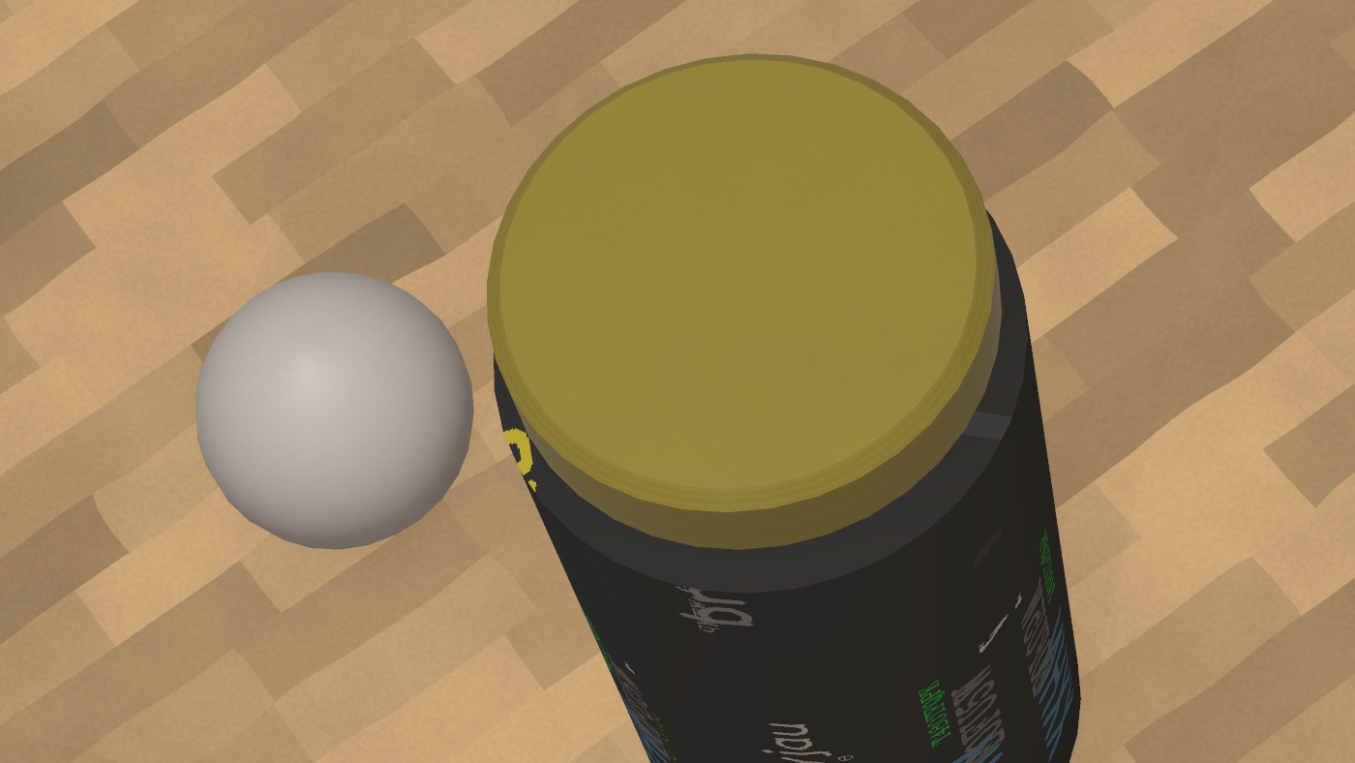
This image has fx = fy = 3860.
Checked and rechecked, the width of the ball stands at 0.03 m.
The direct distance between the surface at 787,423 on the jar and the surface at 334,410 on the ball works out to 0.1 m.
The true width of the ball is 0.03 m.
